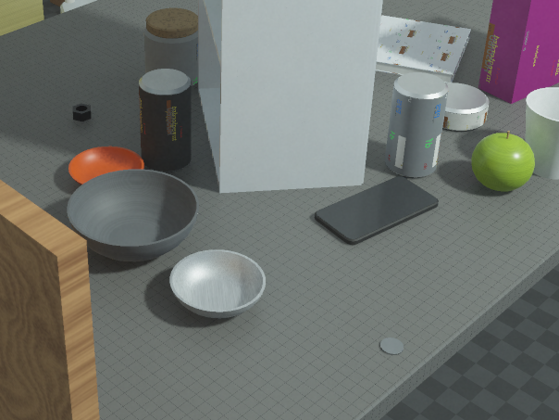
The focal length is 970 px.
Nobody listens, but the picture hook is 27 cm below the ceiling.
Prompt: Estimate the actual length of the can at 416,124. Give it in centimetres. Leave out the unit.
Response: 13.4

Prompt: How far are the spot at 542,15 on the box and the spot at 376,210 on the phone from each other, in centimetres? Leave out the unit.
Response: 41.1

